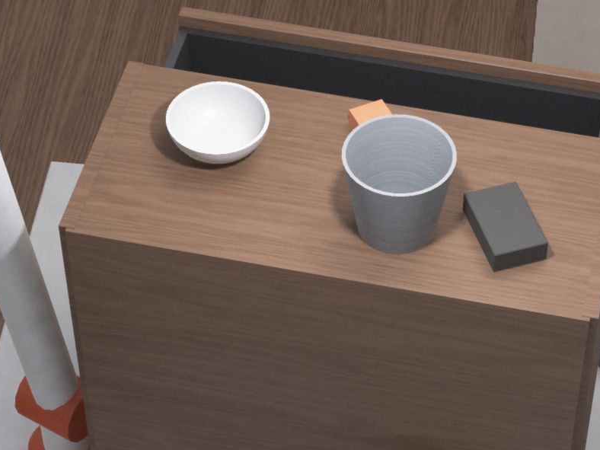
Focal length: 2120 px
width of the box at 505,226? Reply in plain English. About 0.05 m across.
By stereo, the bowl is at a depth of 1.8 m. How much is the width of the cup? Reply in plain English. 0.08 m wide.
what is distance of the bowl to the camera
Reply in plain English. The camera is 1.8 m from the bowl.
